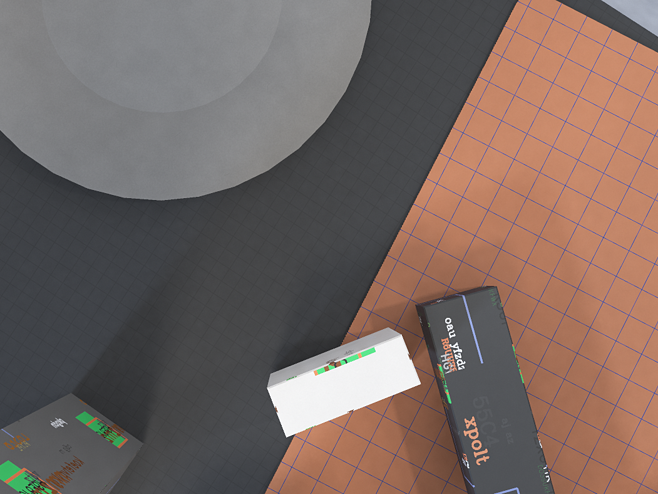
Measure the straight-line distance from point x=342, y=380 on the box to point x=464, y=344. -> 0.079 m
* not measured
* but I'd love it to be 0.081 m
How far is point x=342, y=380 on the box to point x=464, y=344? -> 0.079 m
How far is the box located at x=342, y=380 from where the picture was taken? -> 0.498 m
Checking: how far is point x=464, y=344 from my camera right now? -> 0.537 m
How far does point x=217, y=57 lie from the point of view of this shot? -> 0.573 m
